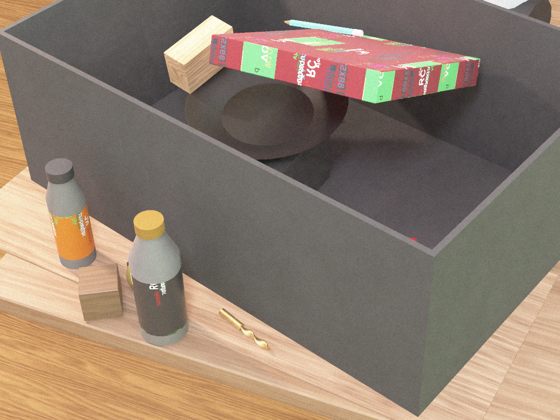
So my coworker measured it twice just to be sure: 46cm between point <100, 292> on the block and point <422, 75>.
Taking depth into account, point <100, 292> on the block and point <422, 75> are 46cm apart.
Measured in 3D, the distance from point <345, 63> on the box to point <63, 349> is 128cm.
